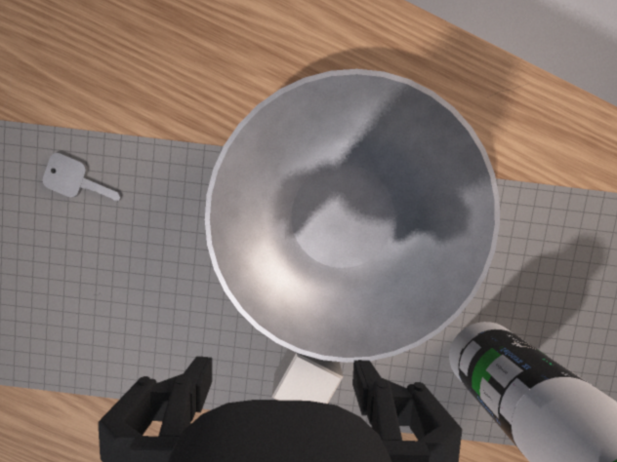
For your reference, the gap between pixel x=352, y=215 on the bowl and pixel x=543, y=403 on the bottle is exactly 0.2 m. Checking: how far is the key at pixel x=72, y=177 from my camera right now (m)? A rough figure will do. around 0.34 m
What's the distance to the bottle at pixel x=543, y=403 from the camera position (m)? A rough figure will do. around 0.25 m
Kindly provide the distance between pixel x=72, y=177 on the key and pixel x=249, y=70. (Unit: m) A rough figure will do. around 0.2 m
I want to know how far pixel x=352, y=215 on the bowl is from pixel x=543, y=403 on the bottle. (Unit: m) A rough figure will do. 0.2 m
